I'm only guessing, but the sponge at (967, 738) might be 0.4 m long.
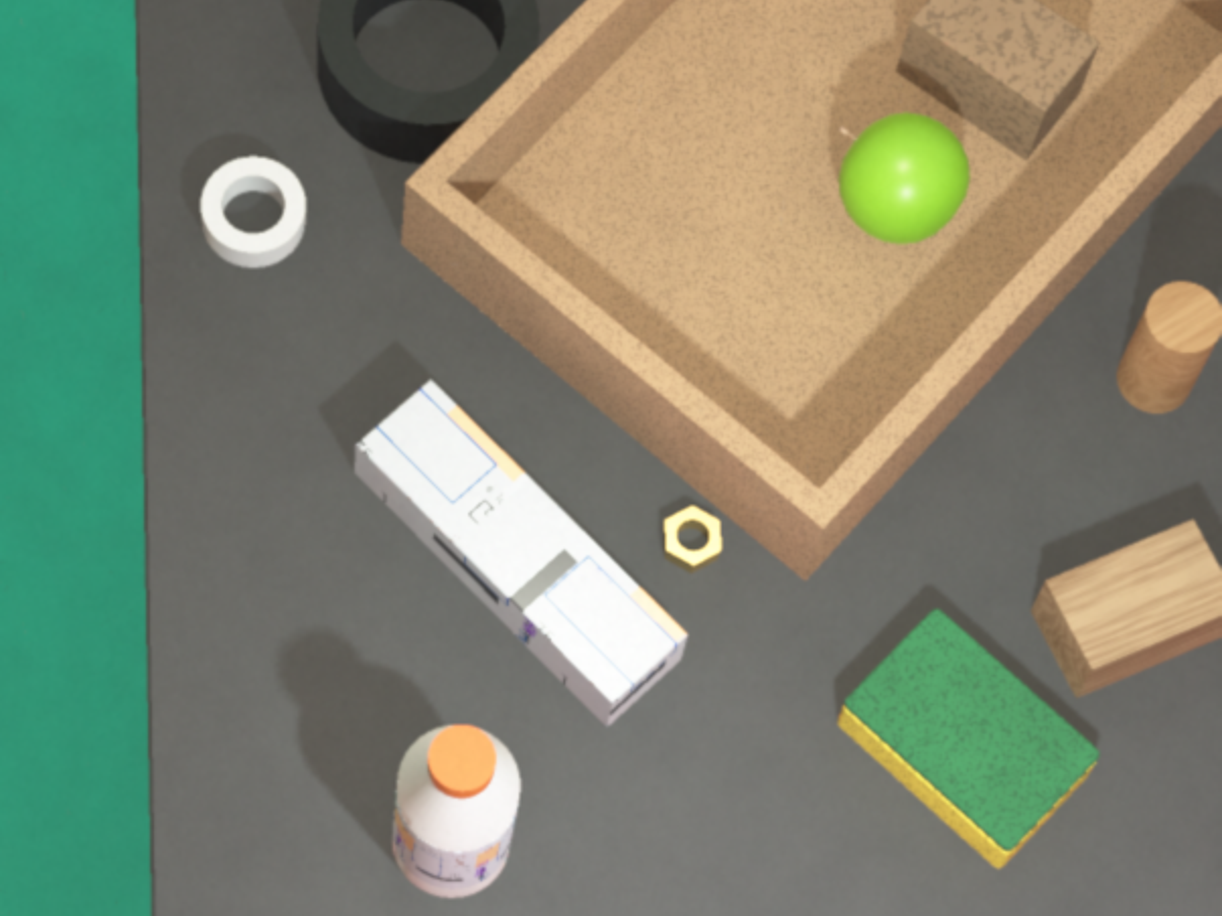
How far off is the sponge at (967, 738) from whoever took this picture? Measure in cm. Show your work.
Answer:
Physical span ≈ 10.3 cm
Endpoints: (883, 661), (1052, 813)
Span in pixels = √((1052 - 883)² + (813 - 661)²) = 227 px
Focal length ≈ 4390 px
Distance = focal length × physical span / span in pixels = 4390 × 10.3 / 227 = 199.2 cm
